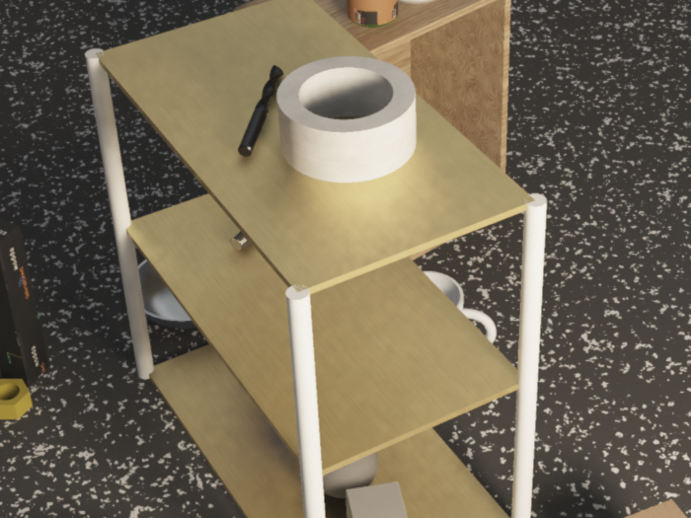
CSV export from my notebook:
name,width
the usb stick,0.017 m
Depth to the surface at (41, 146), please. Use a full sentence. The z-distance from the camera to the surface at (41, 146) is 1.995 m.
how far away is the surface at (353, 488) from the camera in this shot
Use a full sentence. The depth of the surface at (353, 488) is 1.45 m.
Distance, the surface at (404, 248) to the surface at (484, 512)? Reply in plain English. Straight-line distance, the surface at (404, 248) to the surface at (484, 512): 0.399 m.
